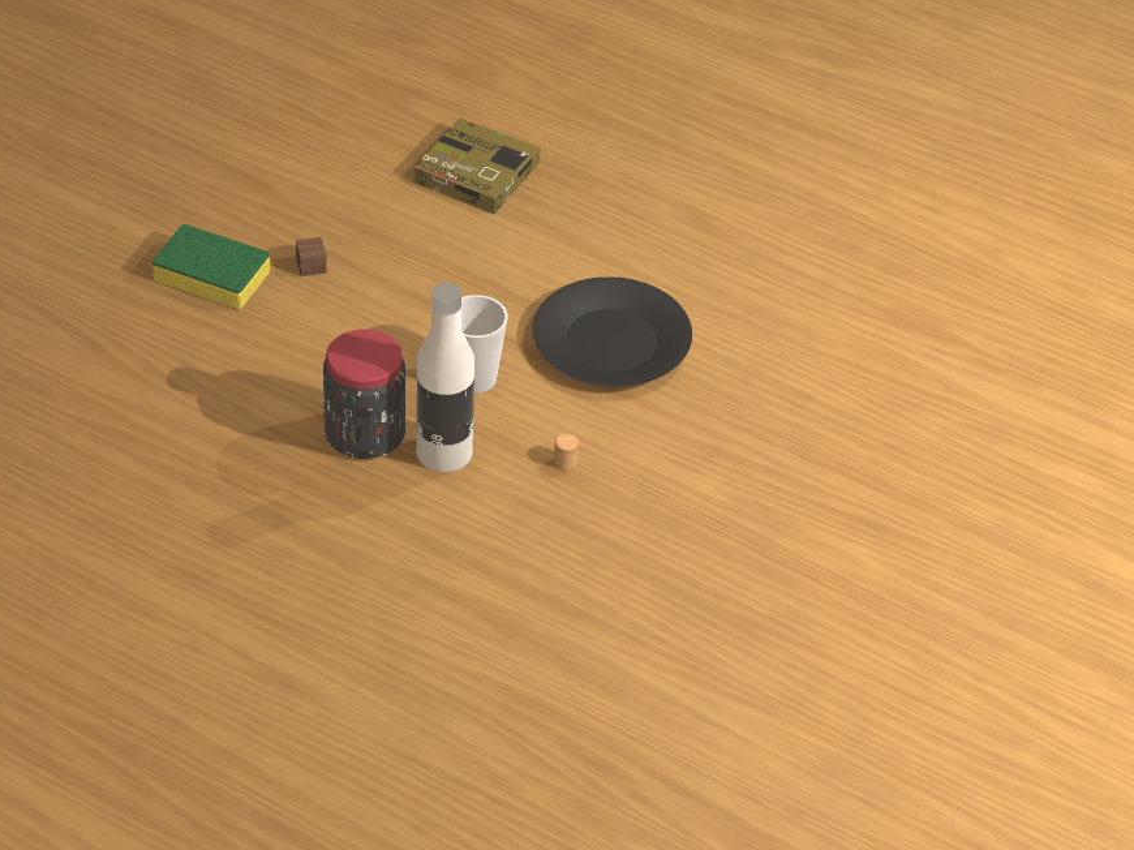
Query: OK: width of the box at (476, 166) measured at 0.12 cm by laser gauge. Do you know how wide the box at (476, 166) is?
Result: That 0.12 cm doesn't fit this picture. I'd estimate 0.12 meters.
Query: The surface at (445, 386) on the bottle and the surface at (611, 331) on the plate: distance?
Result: Roughly 0.31 meters.
